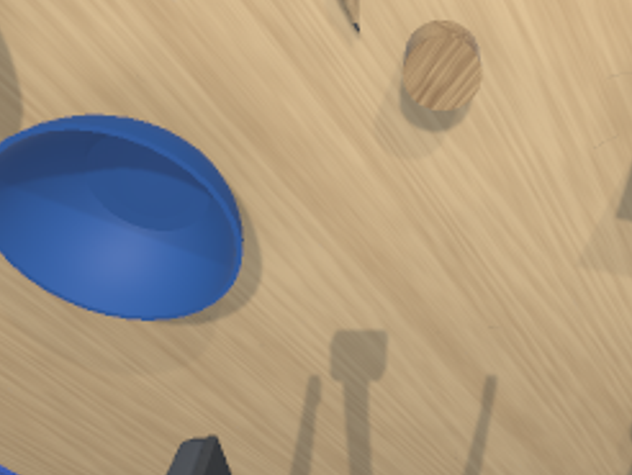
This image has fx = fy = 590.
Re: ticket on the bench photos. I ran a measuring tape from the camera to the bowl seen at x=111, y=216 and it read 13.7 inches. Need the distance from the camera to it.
13.7 inches.
